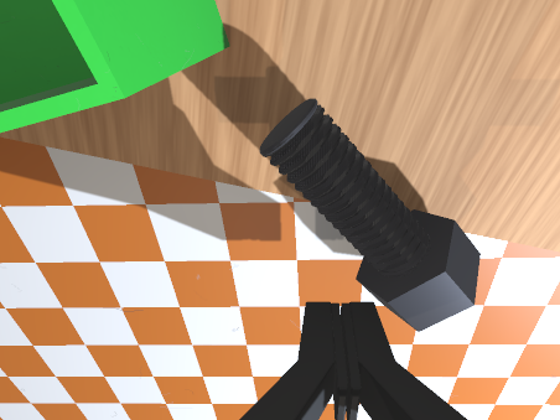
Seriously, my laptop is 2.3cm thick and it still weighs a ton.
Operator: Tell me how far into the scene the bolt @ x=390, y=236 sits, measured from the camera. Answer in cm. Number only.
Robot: 8.6
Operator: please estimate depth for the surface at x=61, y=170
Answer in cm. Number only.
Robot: 11.4
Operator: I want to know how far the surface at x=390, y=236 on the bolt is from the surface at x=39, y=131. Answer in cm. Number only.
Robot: 11
